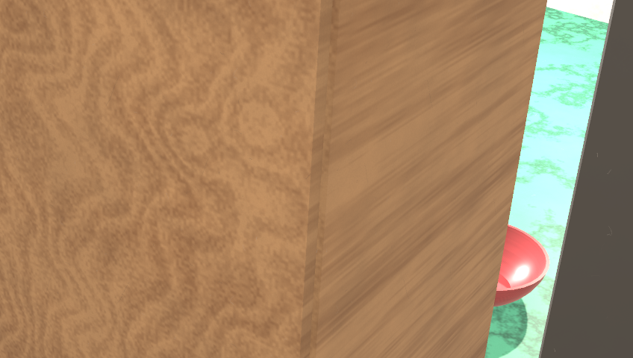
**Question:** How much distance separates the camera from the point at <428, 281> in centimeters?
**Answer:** 55

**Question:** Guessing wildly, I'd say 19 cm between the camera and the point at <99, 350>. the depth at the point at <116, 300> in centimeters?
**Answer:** 52

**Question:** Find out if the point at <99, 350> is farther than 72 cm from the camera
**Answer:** No.

